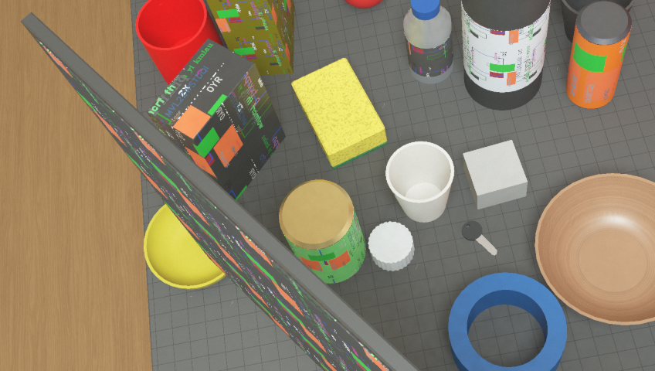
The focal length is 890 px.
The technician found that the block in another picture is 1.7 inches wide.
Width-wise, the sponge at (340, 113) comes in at 2.8 inches.
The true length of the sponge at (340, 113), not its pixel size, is 4.4 inches.
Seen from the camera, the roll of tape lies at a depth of 34.5 inches.
